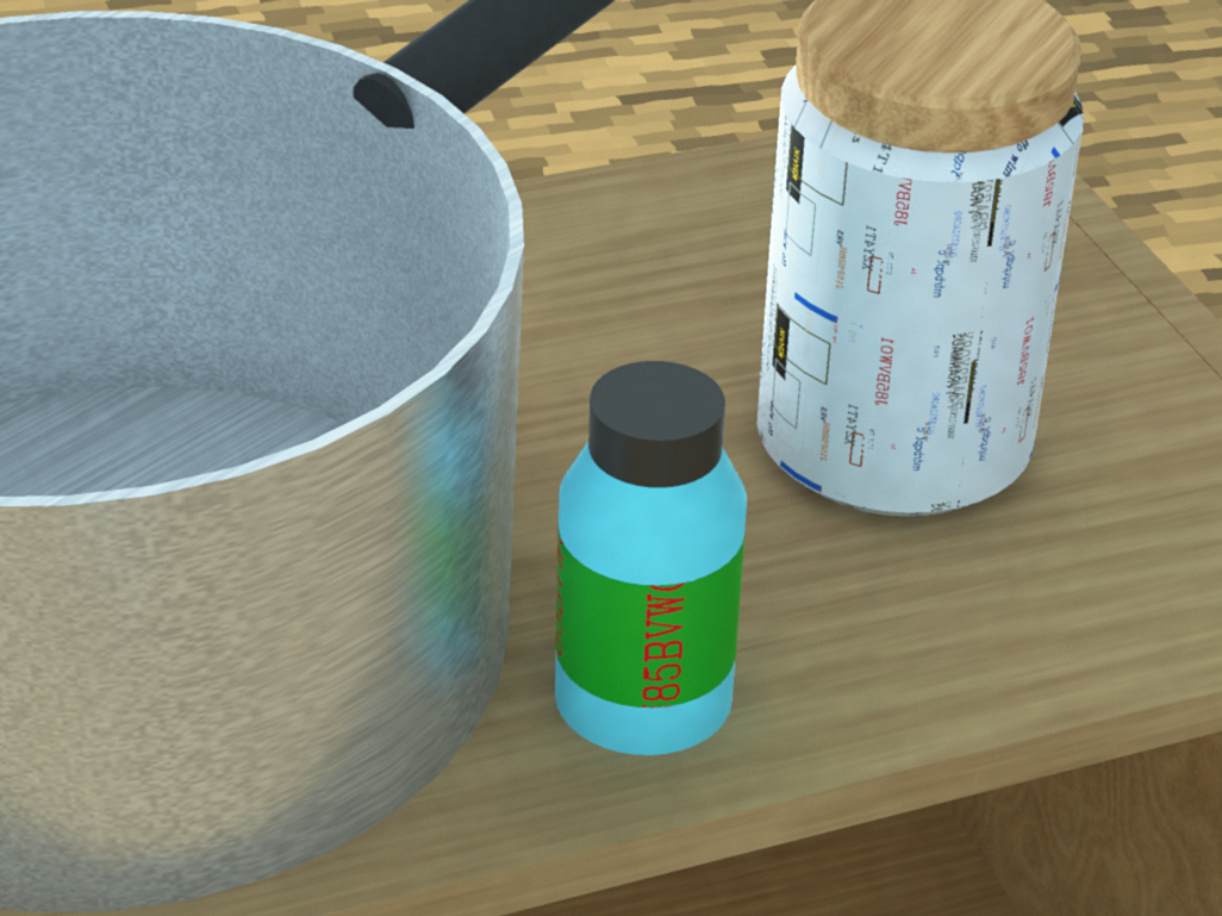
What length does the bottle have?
Approx. 9.4 cm
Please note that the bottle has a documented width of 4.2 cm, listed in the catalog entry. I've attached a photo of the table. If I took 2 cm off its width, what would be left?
2.2 cm
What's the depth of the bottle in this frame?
Approx. 61.1 cm
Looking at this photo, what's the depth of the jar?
Approx. 66.4 cm
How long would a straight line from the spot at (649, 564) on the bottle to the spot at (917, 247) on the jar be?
Approx. 11.2 cm
